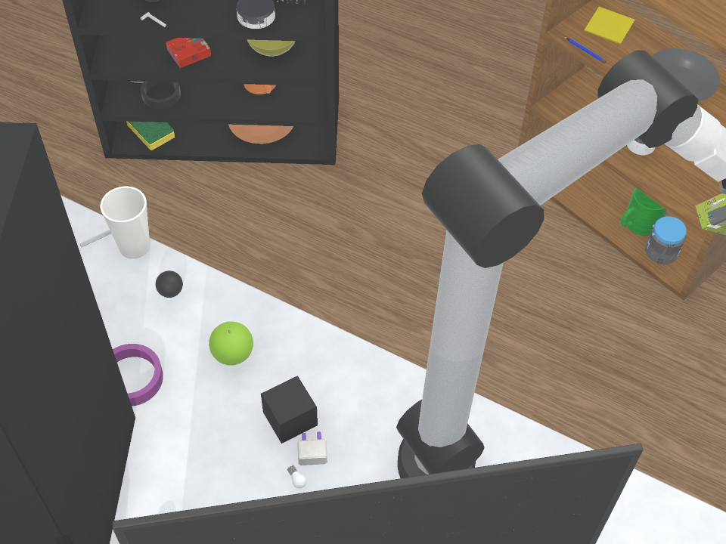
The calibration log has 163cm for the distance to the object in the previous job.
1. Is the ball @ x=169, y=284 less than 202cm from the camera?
Yes
